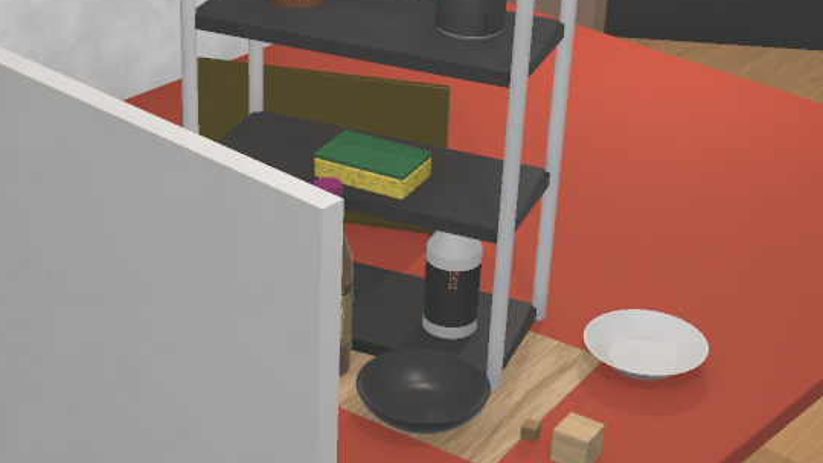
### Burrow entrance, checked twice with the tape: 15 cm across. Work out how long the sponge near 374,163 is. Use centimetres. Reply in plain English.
I make the sponge near 374,163 about 12 cm.

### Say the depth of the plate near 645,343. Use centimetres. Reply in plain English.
Estimated at 190 cm.

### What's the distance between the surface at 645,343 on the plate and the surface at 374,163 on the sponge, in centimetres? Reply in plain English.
Around 39 cm.

